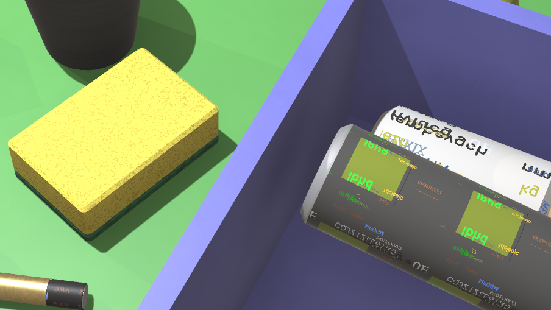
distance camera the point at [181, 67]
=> 70.9 centimetres
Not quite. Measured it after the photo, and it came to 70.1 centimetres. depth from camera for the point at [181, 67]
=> 70.1 centimetres
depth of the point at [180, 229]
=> 63.2 centimetres
